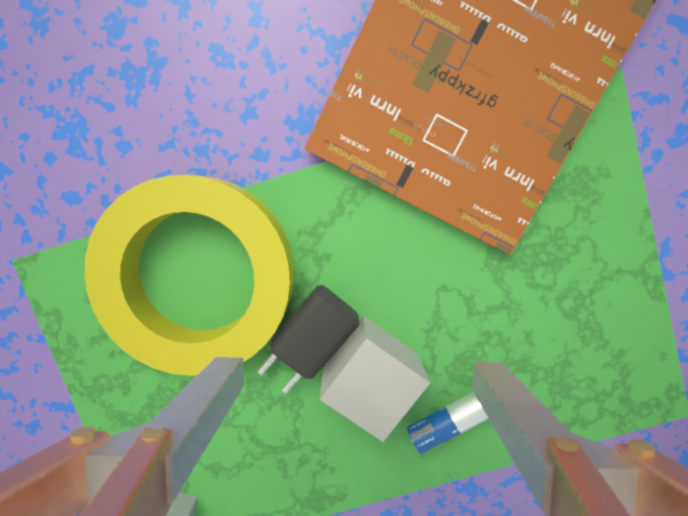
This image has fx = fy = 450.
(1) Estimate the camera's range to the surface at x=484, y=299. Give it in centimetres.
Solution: 27.9 centimetres
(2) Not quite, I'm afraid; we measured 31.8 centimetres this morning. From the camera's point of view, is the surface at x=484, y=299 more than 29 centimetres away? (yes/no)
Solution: Yes
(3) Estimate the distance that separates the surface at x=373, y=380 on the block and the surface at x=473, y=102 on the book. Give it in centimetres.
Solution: 18.7 centimetres
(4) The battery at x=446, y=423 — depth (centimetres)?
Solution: 31.3 centimetres
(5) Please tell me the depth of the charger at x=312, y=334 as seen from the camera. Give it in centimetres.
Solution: 29.4 centimetres
